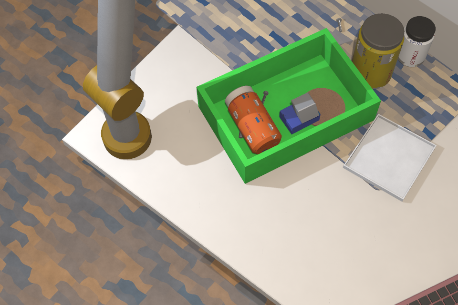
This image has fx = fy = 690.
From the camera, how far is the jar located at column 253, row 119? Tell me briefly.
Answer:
Roughly 1.32 m from the viewpoint.
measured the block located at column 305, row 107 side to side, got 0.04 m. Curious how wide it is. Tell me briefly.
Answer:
0.04 m wide.
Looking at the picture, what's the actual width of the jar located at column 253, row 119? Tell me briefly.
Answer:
0.06 m wide.
